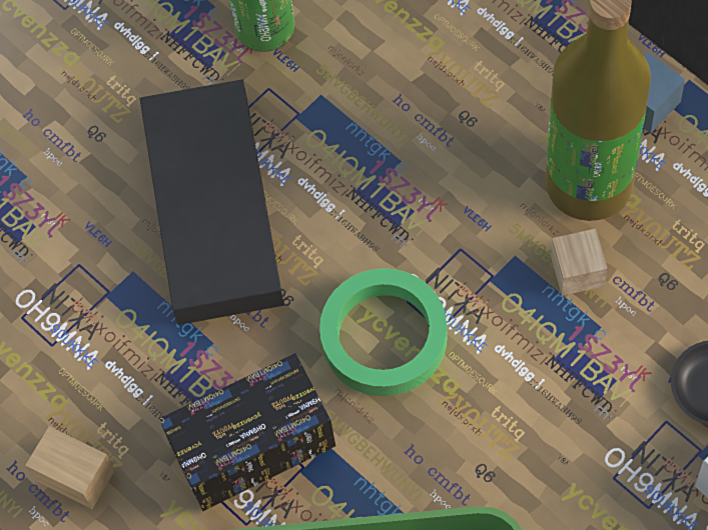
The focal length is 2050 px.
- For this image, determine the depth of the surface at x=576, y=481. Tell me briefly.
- Depth: 165 cm.
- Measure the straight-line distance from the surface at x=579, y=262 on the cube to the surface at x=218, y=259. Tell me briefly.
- The distance is about 30 cm.
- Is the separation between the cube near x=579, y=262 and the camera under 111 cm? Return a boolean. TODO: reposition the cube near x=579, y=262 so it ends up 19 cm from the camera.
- False.
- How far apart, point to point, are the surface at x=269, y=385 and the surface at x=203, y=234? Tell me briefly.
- I get 16 cm.
